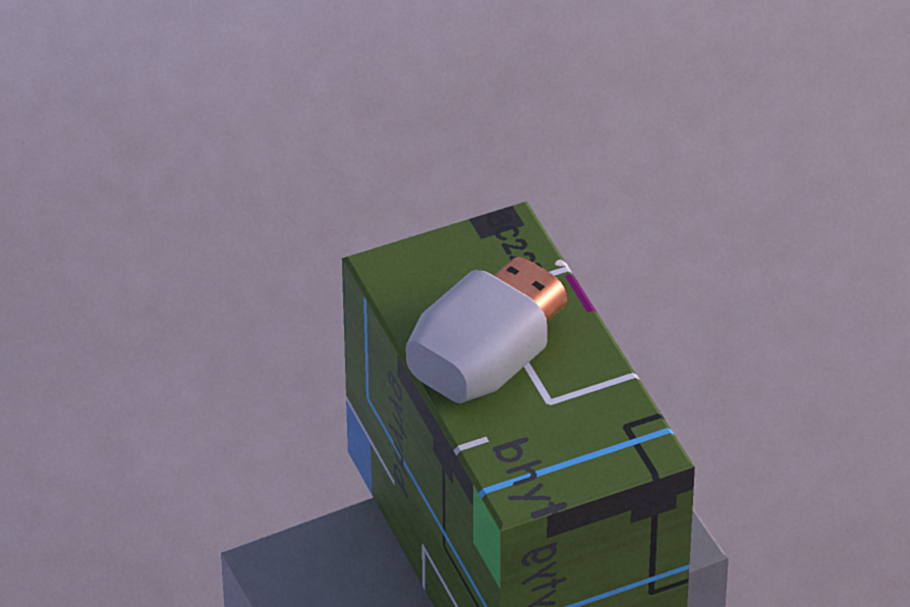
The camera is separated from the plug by 687 millimeters.
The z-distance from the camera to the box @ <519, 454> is 683 millimeters.
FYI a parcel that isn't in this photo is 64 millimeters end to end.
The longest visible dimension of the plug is 28 millimeters.
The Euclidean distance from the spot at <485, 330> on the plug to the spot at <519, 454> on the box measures 21 millimeters.
